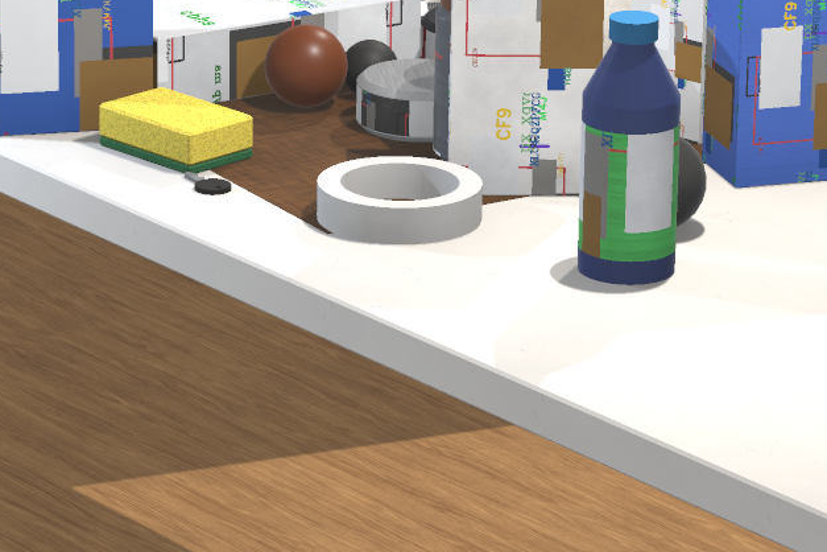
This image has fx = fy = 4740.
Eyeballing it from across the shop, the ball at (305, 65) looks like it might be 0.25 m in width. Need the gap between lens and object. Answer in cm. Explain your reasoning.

True size ≈ 5.5 cm
Endpoints: (265, 66), (346, 66)
Apparent size = 346 - 265 = 81 px
Distance = focal length · true size / apparent size = 4740 · 5.5 / 81 = 321.9 cm
